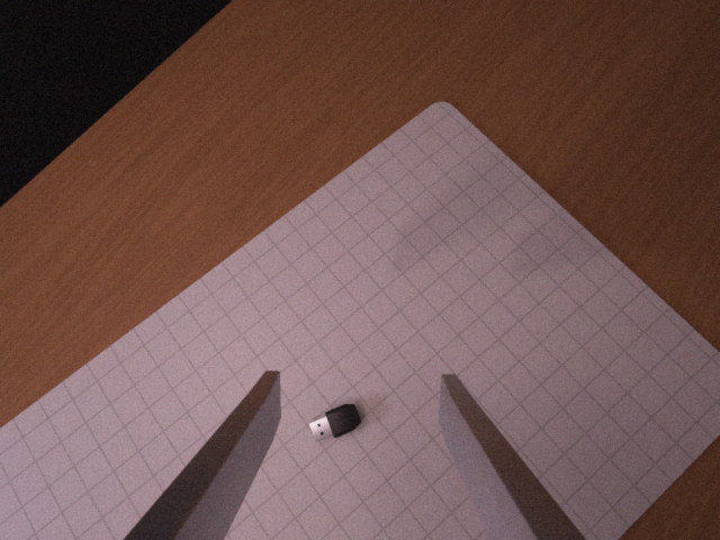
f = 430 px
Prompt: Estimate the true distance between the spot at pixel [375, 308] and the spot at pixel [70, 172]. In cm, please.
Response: 27

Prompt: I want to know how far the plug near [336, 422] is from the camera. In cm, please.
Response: 27.2

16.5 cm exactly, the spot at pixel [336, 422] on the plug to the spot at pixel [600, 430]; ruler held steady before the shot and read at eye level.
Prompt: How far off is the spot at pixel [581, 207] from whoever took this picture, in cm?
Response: 31.9

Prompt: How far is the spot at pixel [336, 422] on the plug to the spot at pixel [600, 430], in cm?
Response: 16.5

